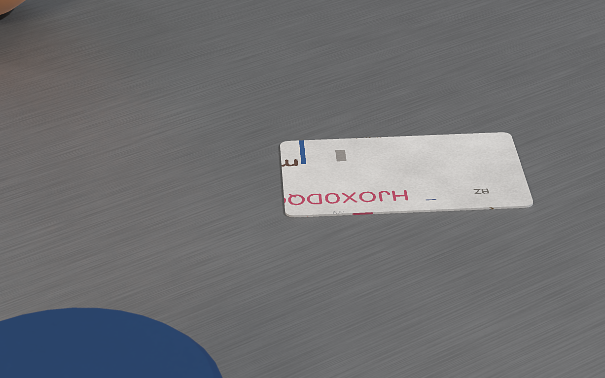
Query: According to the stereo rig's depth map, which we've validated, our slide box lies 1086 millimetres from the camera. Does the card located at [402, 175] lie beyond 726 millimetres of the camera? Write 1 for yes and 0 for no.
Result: 0
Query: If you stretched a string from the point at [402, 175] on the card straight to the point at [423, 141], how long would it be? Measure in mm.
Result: about 27 millimetres
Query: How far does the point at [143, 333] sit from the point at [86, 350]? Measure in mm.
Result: about 12 millimetres
